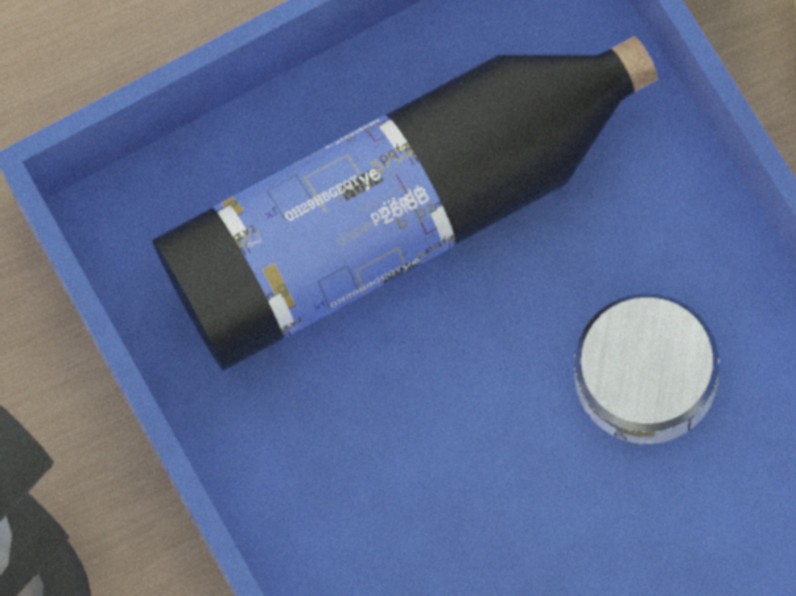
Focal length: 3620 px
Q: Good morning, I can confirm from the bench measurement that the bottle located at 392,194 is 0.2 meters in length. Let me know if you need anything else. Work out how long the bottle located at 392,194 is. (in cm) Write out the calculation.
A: Physical size: about 20.0 cm (your figure)
There's nothing to calculate: the length is 20.0 cm.
